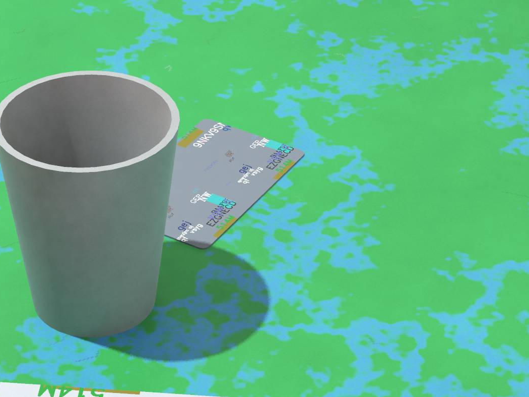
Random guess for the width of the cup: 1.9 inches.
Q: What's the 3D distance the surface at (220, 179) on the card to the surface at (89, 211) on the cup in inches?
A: 5.5
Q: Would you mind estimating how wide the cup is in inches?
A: 2.4
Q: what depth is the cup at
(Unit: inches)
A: 24.7
